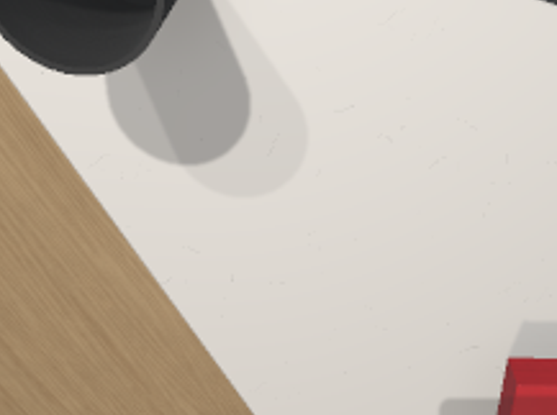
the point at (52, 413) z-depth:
168.8 centimeters
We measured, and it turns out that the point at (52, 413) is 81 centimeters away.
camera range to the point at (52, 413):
81 centimeters
